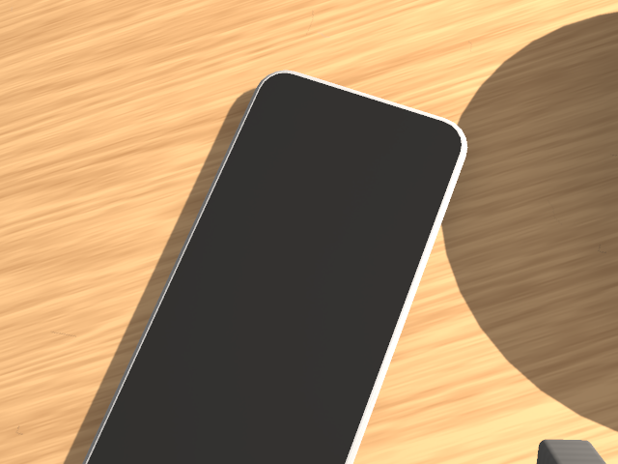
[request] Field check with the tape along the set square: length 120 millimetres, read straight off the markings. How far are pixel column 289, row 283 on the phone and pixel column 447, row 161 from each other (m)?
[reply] 0.06 meters
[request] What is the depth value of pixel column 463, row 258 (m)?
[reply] 0.174 meters
